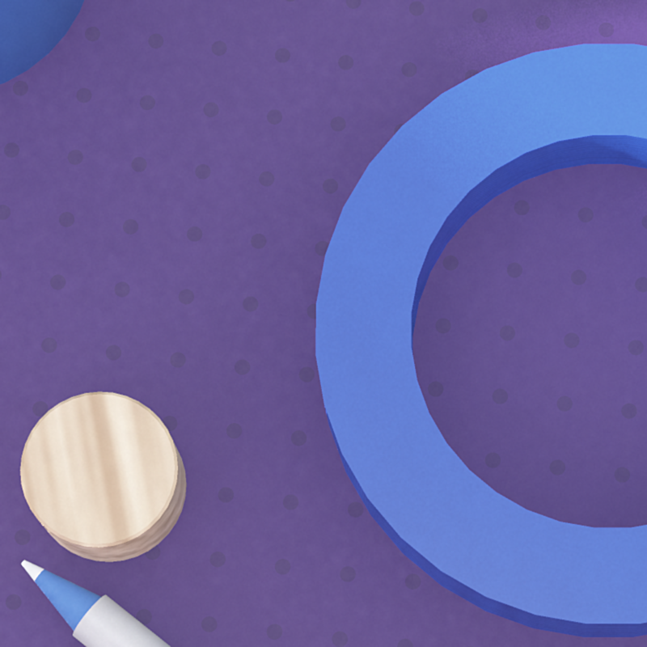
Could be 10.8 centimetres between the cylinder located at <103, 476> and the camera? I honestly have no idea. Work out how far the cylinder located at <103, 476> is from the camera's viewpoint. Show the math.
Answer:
Physical size ≈ 2.9 cm
Edge pixels: (33, 512), (173, 442)
Size in pixels = √((173 - 33)² + (512 - 442)²) = 157 px
Focal length ≈ 3650 px
Depth = focal length · physical size / size in pixels = 3650 · 2.9 / 157 = 67.4 cm
